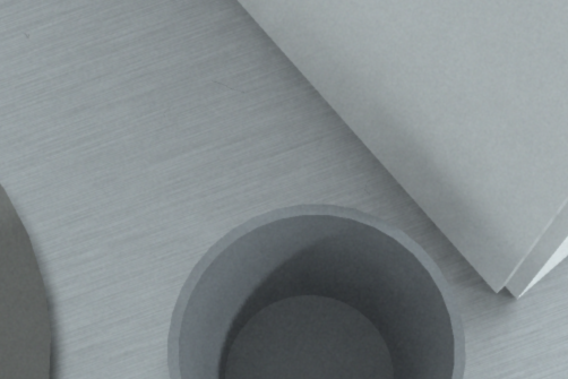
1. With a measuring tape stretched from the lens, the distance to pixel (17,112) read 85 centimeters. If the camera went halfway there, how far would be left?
That would be 42.5 centimeters.
